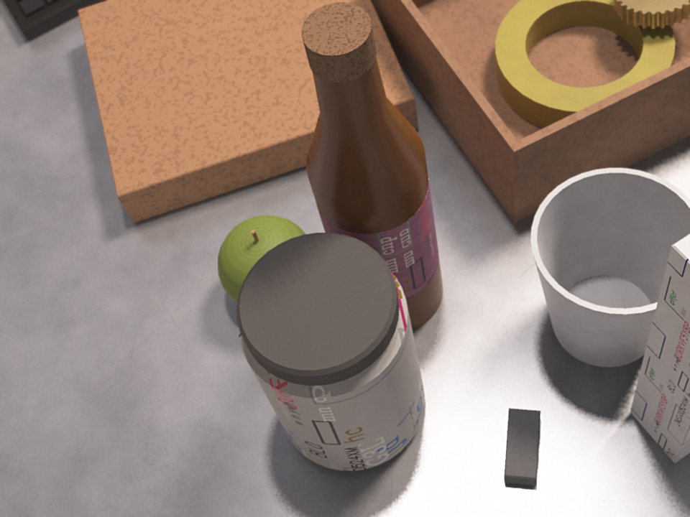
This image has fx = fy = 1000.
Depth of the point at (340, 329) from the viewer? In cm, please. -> 46.4
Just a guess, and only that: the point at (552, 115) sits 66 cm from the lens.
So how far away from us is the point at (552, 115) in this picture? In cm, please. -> 64.5
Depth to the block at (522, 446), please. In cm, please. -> 54.4
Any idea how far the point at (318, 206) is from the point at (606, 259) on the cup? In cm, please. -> 18.4
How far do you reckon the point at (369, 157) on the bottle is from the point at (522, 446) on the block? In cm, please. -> 18.8
